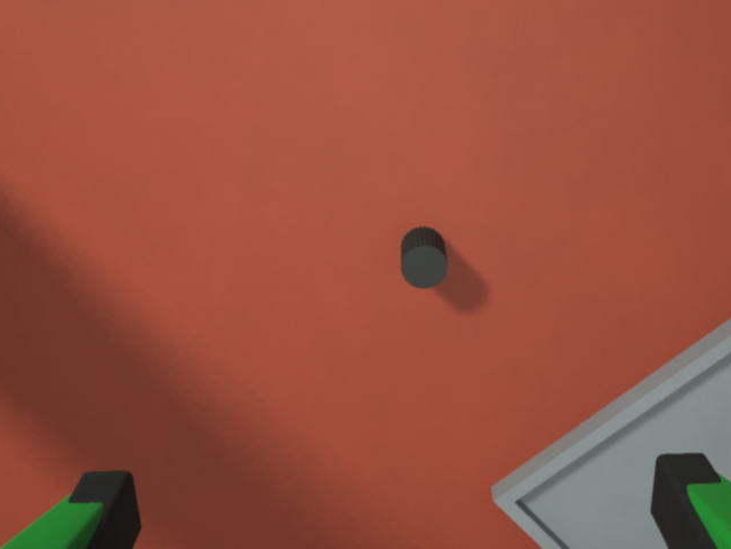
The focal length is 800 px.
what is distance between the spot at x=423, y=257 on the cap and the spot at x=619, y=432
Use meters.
0.14 m.
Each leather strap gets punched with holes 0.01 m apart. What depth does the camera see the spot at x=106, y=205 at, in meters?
0.35 m.
